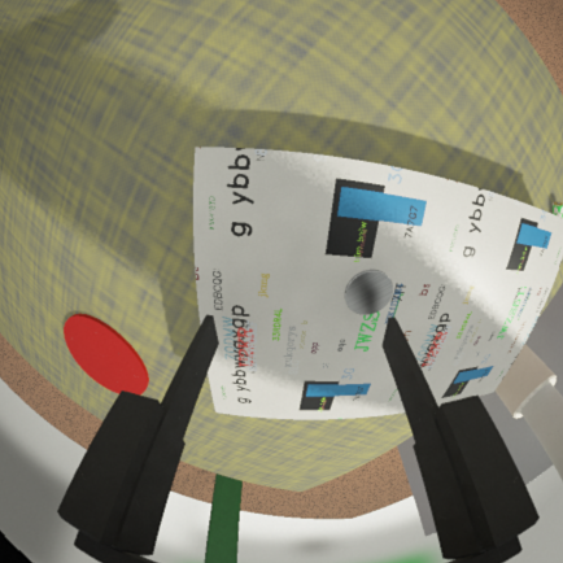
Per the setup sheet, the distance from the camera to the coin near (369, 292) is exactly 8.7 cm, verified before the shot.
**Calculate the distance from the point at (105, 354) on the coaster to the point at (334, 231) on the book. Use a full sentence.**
Taking depth into account, the point at (105, 354) on the coaster and the point at (334, 231) on the book are 17.4 cm apart.

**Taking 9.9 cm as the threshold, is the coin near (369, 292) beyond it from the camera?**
no

